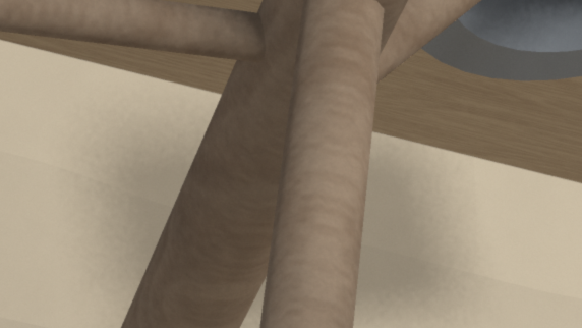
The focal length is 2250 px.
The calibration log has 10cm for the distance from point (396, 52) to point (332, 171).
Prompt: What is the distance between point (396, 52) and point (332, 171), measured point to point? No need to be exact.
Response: I get 10cm.

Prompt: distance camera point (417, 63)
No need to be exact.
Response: 244cm.

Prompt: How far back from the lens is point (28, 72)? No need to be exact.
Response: 85cm.

